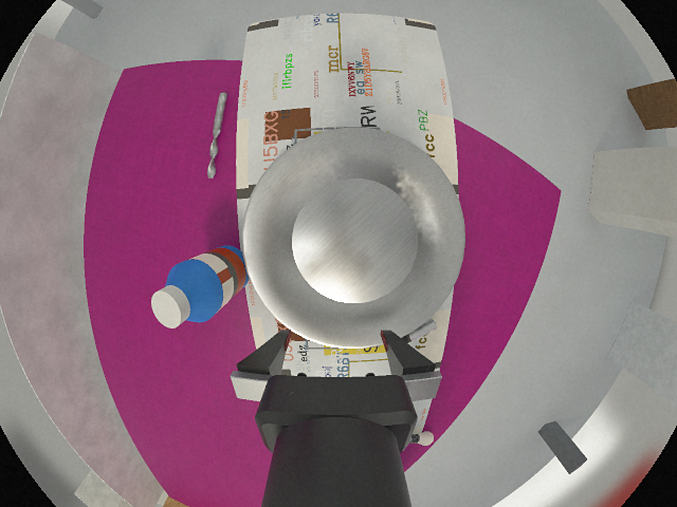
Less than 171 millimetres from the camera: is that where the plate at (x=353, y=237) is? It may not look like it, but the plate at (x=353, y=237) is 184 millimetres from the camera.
no
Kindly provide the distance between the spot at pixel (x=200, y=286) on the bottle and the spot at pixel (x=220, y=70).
Straight line: 197 millimetres.
